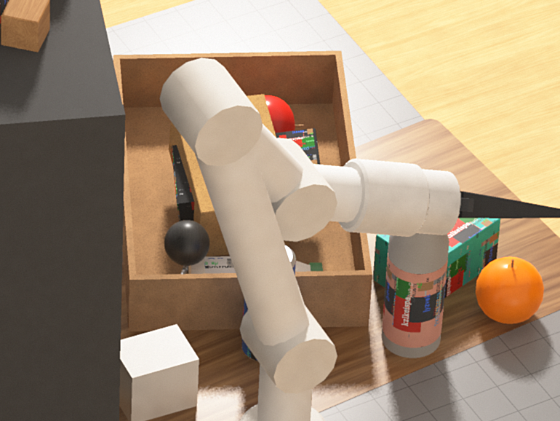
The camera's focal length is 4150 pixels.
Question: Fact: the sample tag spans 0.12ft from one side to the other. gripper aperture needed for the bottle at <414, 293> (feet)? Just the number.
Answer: 0.2

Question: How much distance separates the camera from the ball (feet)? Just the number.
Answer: 14.6

